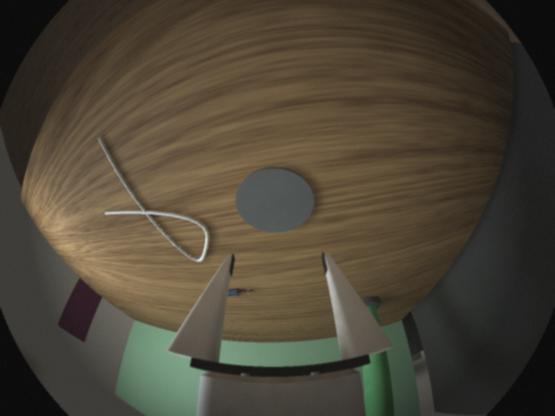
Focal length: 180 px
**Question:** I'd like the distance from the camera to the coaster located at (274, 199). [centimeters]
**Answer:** 19.4

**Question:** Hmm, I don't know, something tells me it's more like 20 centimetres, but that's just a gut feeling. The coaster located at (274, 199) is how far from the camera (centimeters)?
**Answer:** 19.4

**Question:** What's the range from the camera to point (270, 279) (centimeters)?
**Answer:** 30.1

